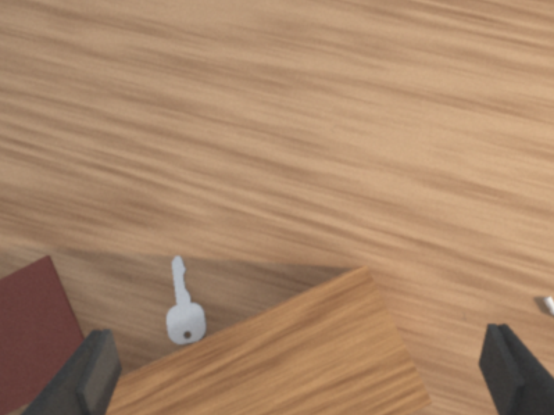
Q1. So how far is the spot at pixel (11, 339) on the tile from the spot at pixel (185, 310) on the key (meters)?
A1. 0.091

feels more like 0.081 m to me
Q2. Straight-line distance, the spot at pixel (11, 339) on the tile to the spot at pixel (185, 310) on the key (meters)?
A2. 0.091

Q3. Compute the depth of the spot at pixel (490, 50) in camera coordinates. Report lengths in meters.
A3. 0.265

